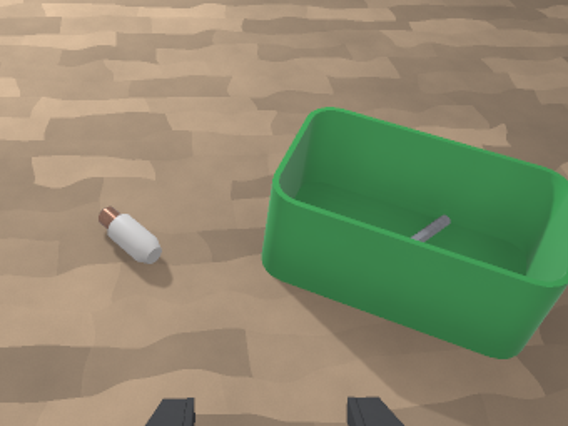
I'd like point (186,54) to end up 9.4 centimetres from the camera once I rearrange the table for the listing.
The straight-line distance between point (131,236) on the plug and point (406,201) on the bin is 17.6 centimetres.
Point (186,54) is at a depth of 51.5 centimetres.
